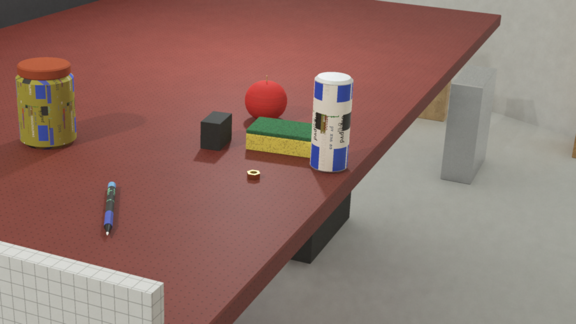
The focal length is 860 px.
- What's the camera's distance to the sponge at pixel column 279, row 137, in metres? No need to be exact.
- That's 1.26 m.
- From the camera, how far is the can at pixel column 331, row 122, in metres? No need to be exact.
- The can at pixel column 331, row 122 sits about 1.17 m away.
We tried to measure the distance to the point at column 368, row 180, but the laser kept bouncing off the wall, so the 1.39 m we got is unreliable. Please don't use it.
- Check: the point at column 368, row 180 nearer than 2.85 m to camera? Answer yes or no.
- no
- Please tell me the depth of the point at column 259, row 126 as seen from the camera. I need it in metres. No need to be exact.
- It's roughly 1.28 m from the lens.
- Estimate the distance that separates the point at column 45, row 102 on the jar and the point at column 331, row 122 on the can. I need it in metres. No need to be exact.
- approx 0.4 m
